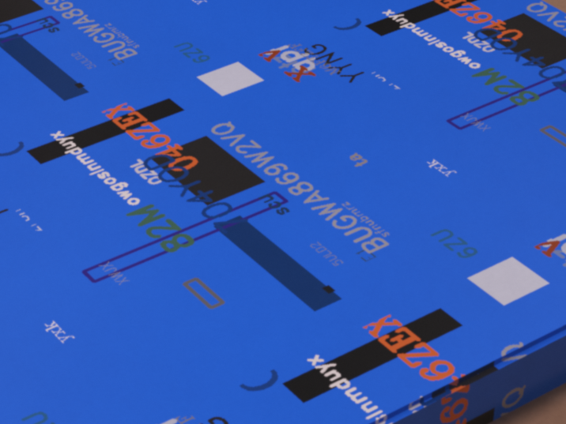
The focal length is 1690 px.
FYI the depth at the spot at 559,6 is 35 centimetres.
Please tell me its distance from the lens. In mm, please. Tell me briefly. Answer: That's 350 mm.
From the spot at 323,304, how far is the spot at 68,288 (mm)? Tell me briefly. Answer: 39 mm
